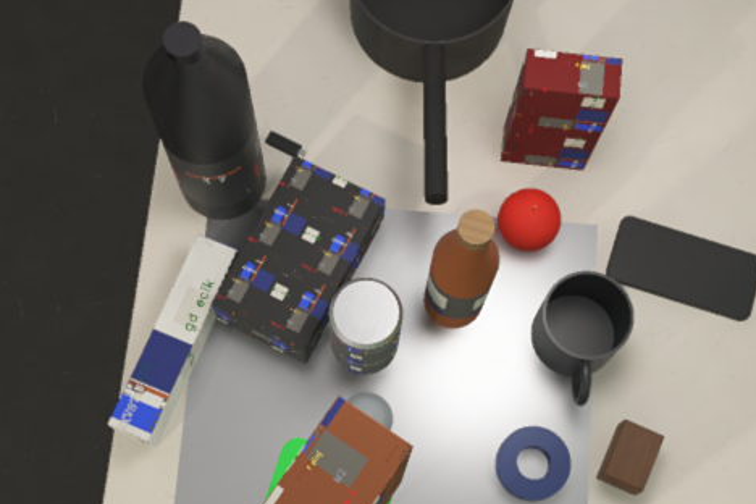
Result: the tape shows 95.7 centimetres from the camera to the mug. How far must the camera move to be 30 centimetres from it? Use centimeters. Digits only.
65.7

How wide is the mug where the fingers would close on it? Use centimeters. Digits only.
6.6

